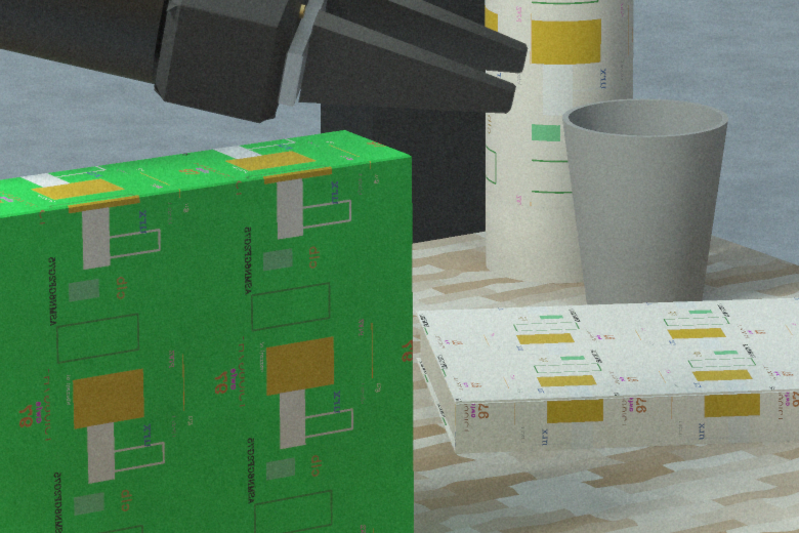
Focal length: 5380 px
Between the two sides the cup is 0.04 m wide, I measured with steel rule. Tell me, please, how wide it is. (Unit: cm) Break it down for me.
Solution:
True size = 4.0 cm (as stated)
There's nothing to calculate: the width is 4.0 cm.
